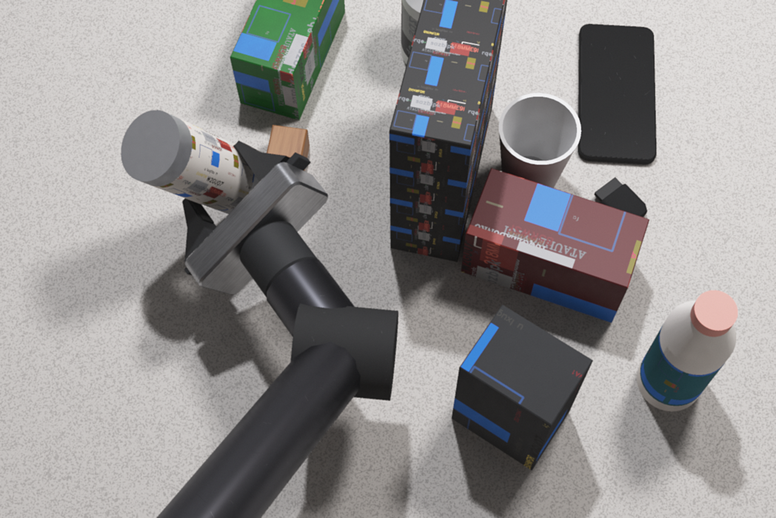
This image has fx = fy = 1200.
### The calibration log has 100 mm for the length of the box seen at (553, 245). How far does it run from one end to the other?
The stated value is 100 mm.

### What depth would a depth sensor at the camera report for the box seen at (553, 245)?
It's 710 mm away.

